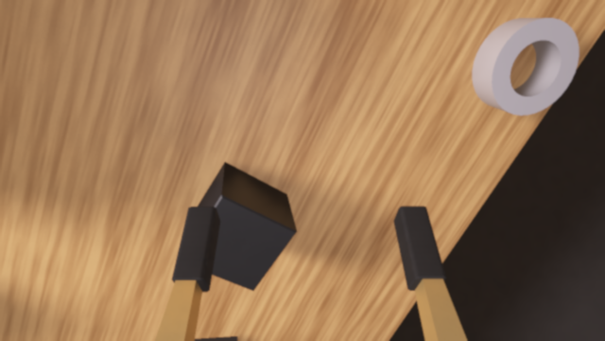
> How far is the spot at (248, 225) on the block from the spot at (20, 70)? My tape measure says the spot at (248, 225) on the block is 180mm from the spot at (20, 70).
180mm.
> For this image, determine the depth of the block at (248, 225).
235mm.
